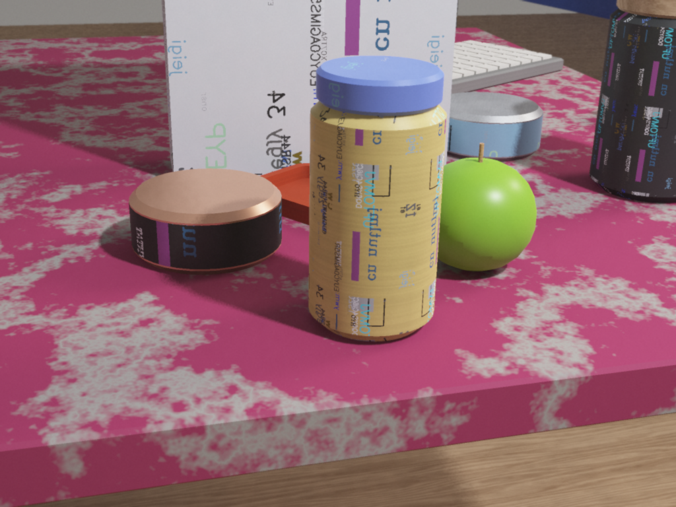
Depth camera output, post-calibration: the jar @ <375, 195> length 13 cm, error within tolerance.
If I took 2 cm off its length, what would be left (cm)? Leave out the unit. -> 11
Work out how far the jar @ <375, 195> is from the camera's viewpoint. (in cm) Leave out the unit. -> 39.5
